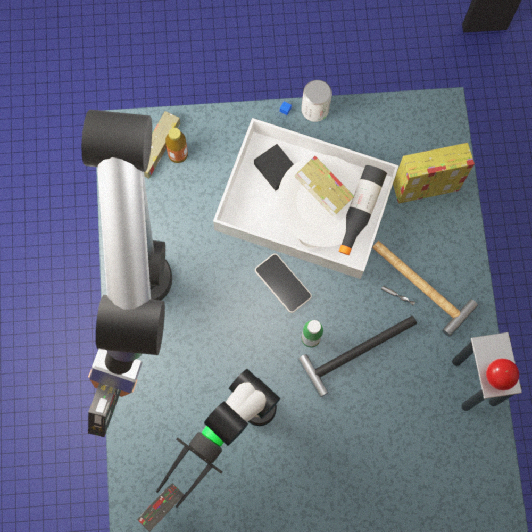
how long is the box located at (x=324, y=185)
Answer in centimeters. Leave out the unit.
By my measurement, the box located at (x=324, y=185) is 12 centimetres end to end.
12
